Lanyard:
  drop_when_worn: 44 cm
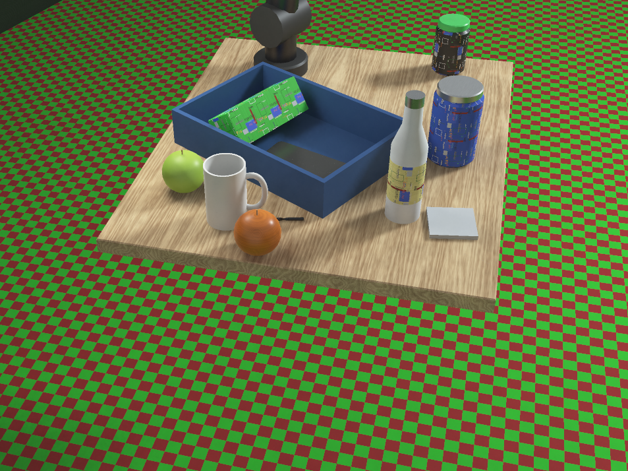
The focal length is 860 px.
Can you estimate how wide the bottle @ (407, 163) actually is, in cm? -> 6 centimetres
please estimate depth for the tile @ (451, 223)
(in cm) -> 145 centimetres
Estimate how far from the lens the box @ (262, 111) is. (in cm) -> 164 centimetres
